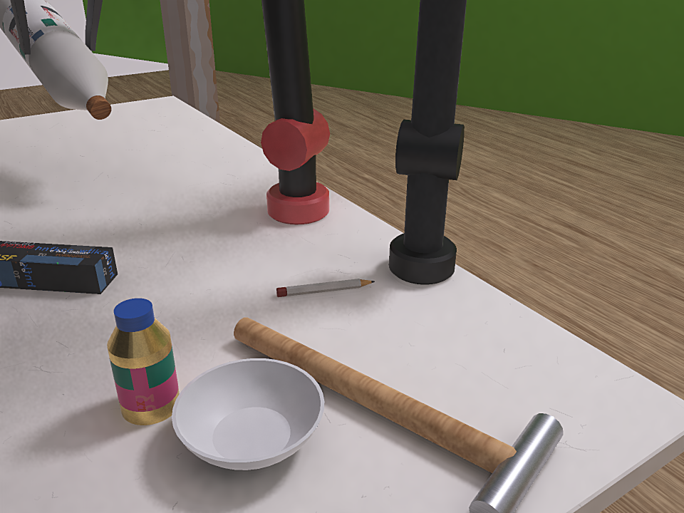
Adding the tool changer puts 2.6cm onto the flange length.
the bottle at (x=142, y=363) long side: 11cm
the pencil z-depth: 71cm
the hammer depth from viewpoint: 50cm
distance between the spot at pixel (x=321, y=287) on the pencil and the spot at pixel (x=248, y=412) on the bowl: 21cm
